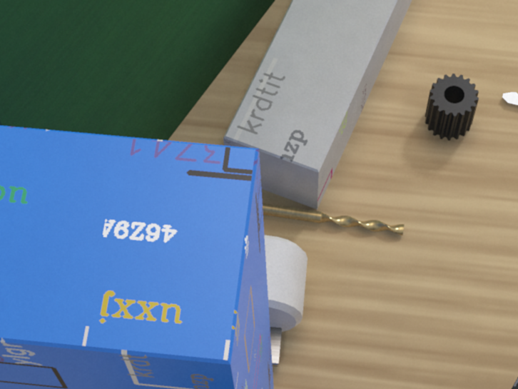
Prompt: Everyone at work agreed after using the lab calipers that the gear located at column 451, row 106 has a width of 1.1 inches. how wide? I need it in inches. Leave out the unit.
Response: 1.1

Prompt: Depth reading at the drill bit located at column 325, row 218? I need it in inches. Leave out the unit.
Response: 26.6

